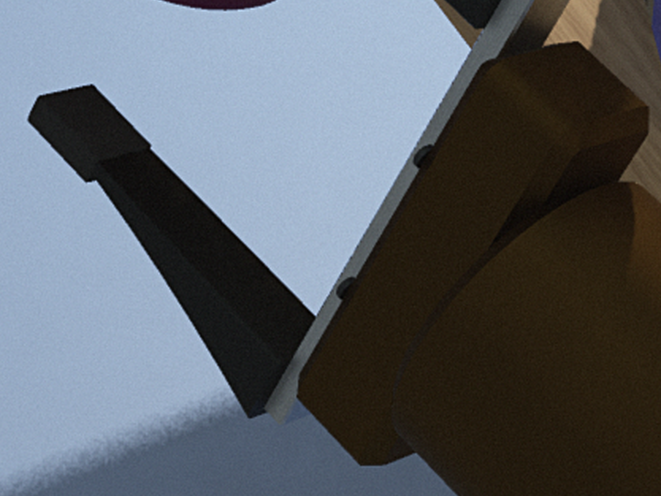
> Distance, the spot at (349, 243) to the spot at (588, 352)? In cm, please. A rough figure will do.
120 centimetres.
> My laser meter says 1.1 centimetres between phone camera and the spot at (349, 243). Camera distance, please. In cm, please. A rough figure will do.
I think there's been a mix-up: it looks like 173 centimetres, not 1.1 centimetres.
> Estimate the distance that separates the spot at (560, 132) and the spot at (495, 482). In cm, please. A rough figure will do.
6 centimetres.
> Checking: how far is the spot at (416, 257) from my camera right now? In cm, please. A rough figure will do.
56 centimetres.
